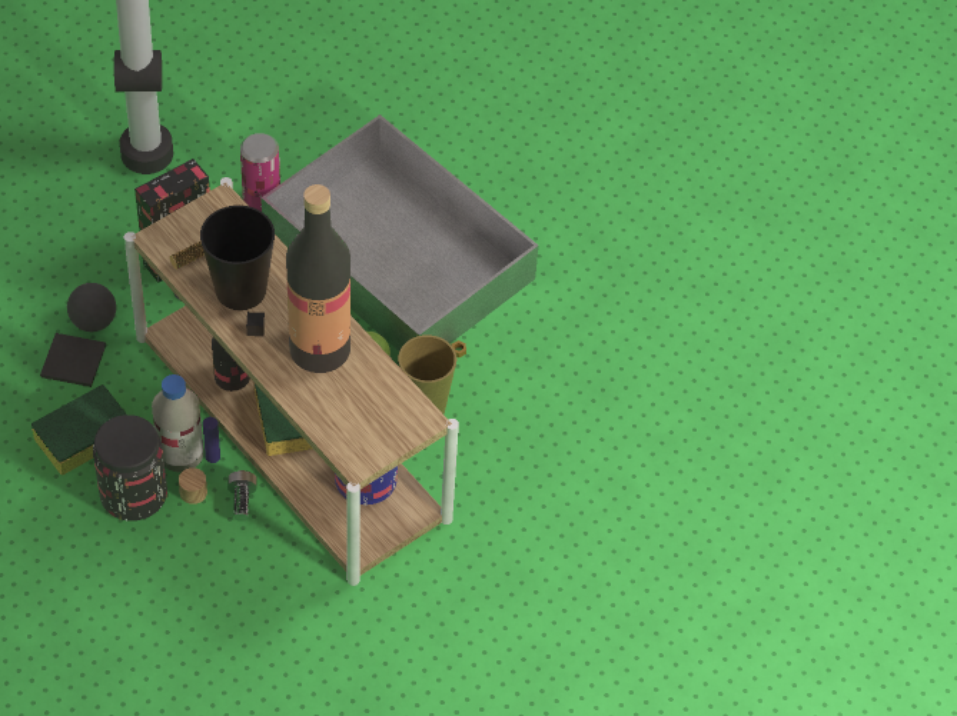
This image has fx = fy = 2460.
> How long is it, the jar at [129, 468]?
0.14 m or so.
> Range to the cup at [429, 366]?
It's 3.24 m away.
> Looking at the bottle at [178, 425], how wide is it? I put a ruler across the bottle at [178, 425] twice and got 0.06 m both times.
0.06 m wide.
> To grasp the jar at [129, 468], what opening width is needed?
0.09 m
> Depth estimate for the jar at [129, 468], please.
Depth: 3.16 m.
